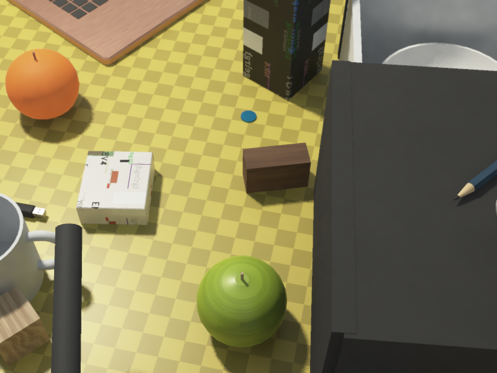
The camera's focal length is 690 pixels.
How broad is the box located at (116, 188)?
74 millimeters
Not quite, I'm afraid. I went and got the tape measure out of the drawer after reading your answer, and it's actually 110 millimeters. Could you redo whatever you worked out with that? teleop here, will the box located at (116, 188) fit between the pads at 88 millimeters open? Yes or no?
No
